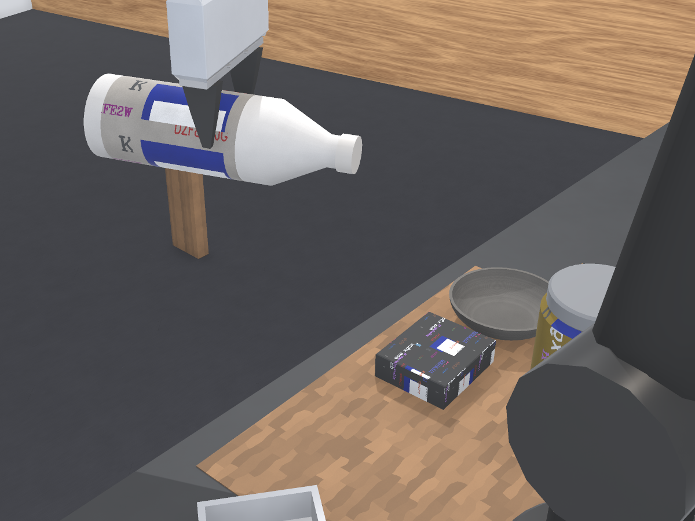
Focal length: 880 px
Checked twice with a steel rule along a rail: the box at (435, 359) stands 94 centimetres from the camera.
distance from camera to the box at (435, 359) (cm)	94
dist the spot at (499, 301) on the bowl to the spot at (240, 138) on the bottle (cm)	43.2
